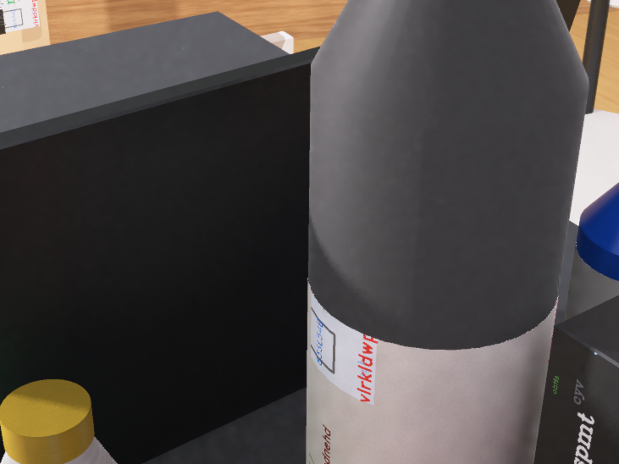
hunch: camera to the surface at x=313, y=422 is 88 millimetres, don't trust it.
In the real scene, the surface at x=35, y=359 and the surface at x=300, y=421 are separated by 168 millimetres, point to point.
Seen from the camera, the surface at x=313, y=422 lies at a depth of 413 millimetres.
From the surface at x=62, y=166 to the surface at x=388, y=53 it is 127 millimetres.
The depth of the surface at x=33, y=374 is 447 millimetres.
